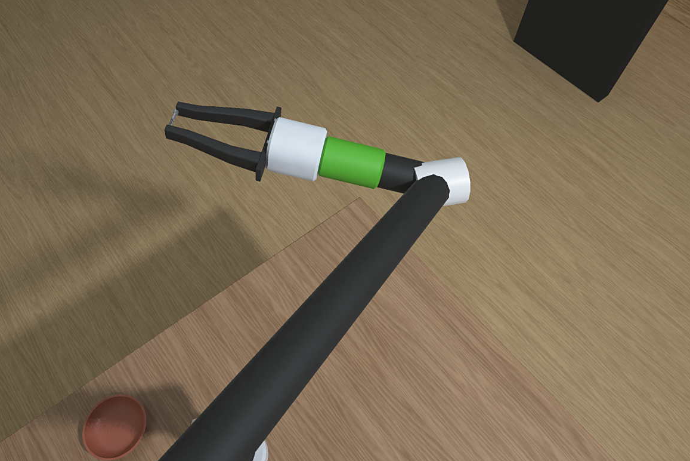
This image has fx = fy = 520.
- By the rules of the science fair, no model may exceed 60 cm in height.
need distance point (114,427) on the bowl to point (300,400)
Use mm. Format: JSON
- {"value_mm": 282}
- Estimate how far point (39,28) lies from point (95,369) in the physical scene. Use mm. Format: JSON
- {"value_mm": 1614}
